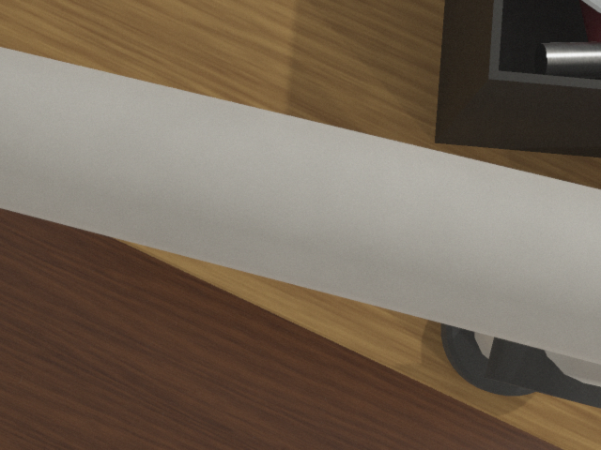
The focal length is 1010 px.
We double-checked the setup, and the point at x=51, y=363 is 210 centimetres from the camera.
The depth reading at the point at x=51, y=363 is 210 centimetres.
